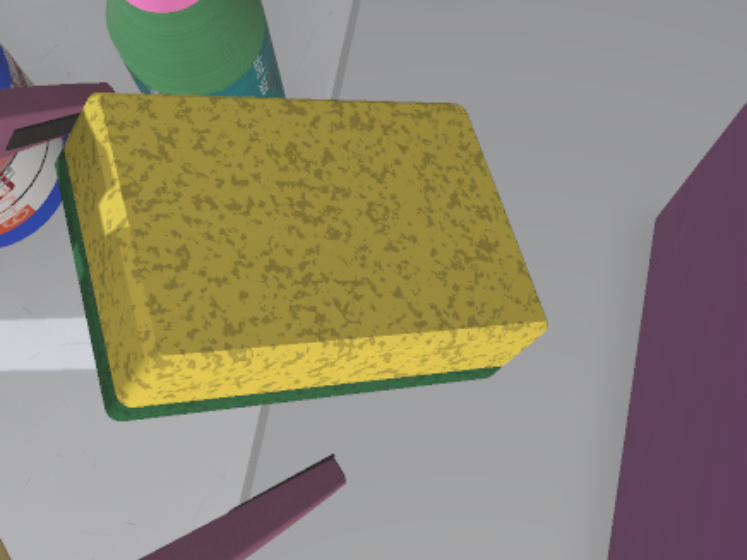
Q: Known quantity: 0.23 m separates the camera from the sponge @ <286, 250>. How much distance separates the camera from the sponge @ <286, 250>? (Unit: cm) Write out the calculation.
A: Distance = 23.0 cm, as given
Answer: 23.0 cm
